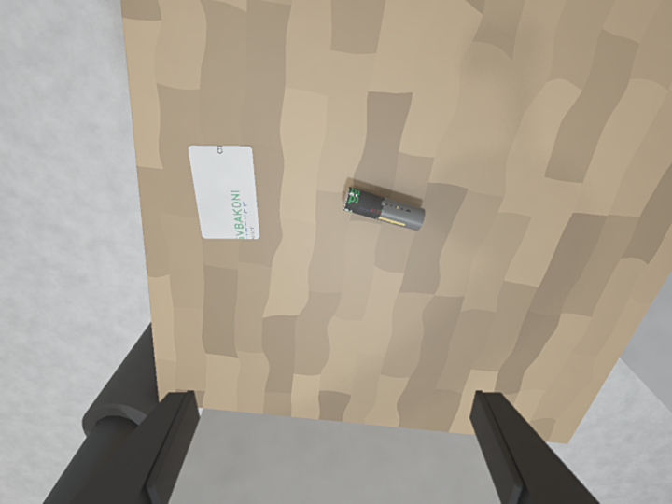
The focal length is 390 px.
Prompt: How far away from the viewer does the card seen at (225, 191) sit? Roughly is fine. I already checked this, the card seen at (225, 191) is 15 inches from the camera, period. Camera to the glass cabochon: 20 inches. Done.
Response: 15 inches, as you mentioned.

